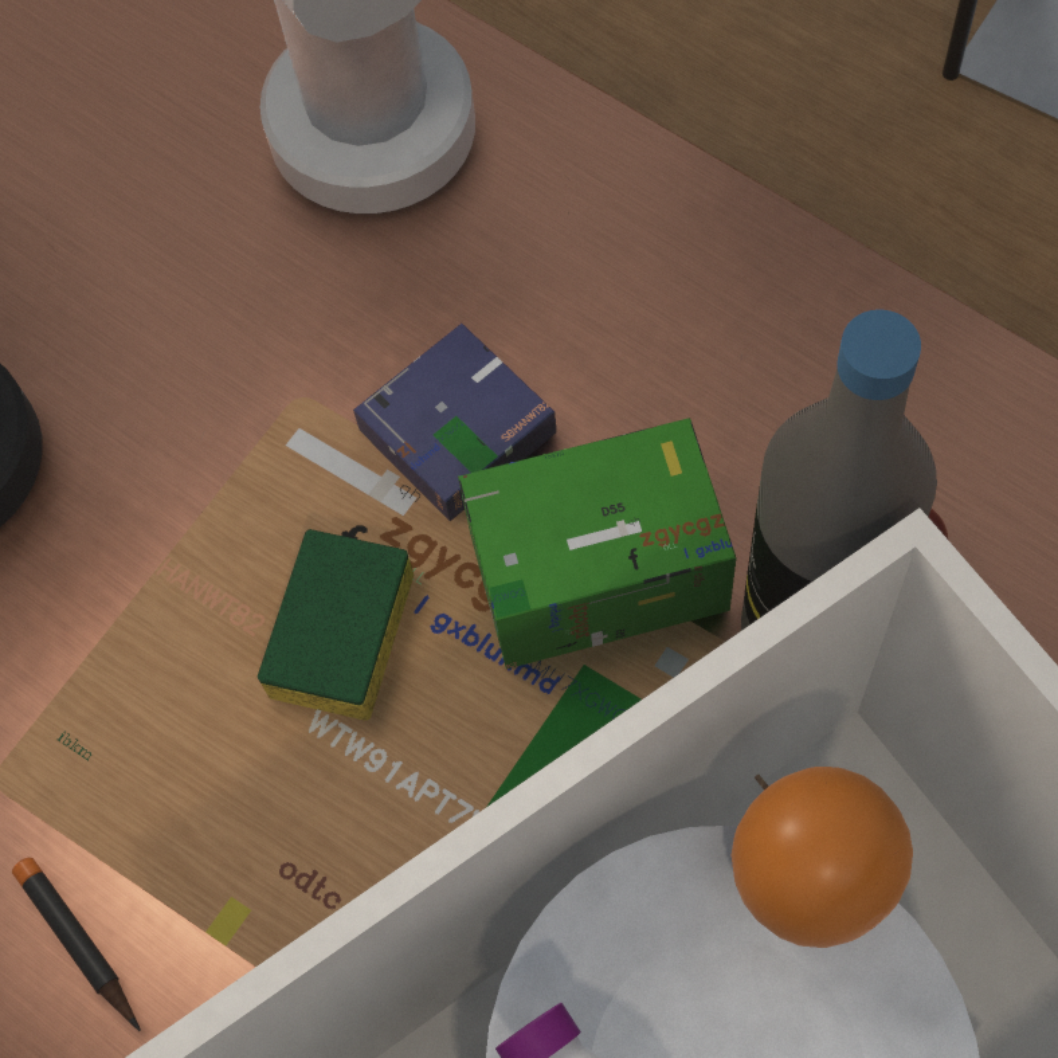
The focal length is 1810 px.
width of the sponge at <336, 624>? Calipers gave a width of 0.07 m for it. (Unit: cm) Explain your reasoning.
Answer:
Physical size = 7.0 cm (your figure)
So the width is 7.0 cm.
